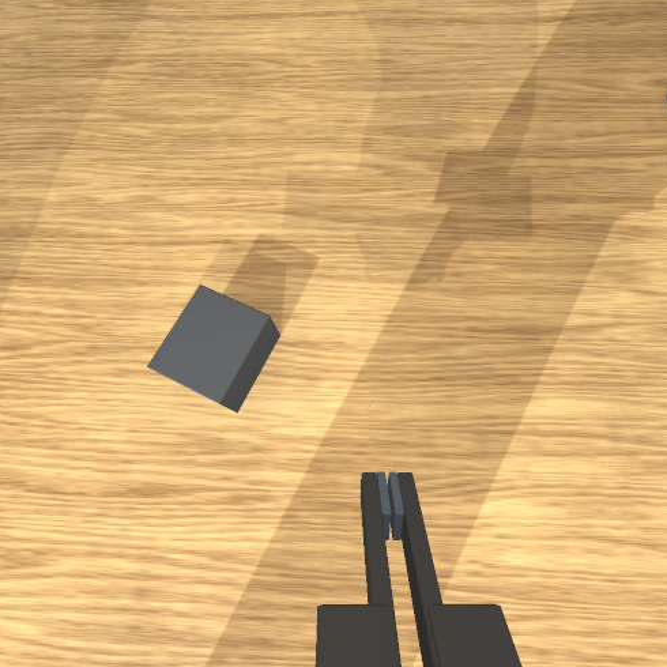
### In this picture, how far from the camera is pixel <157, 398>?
It's roughly 22.1cm from the lens.

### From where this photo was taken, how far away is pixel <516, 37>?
Roughly 30cm.

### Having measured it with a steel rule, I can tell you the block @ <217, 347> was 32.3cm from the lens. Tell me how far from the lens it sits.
32.3cm, as you mentioned.

